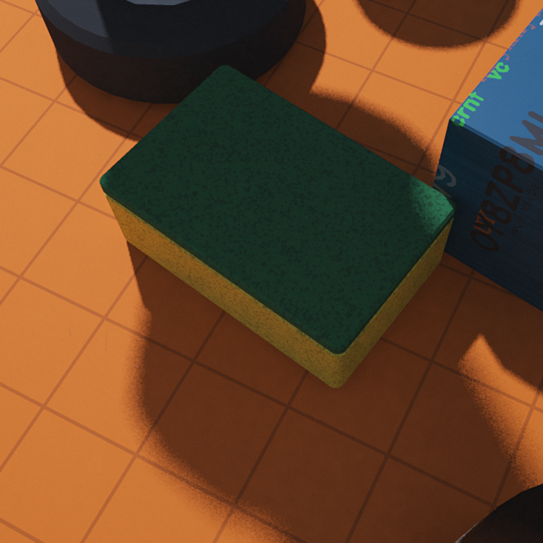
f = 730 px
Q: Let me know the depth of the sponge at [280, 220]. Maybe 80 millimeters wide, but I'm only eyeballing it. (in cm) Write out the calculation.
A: Real size ≈ 8.0 cm
Endpoints: (211, 301), (335, 129)
Apparent size = sqrt((335 - 211)^2 + (301 - 129)^2) = 212 px
Depth = focal length * real size / apparent size = 730 * 8.0 / 212 = 27.5 cm
